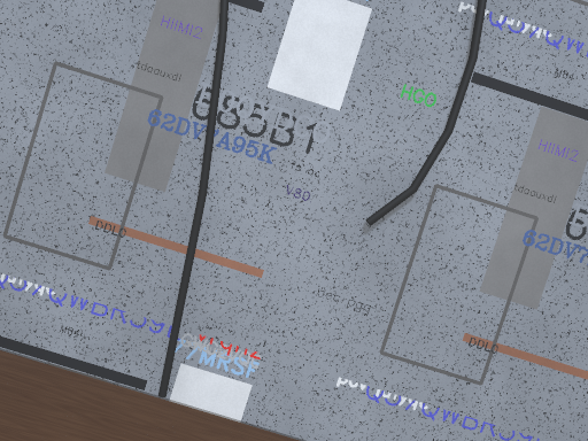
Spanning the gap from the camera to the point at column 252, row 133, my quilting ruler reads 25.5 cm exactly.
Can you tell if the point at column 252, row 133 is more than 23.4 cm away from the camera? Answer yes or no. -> Yes
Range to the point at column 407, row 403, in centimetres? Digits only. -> 26.3
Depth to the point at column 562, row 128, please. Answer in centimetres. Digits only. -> 25.8
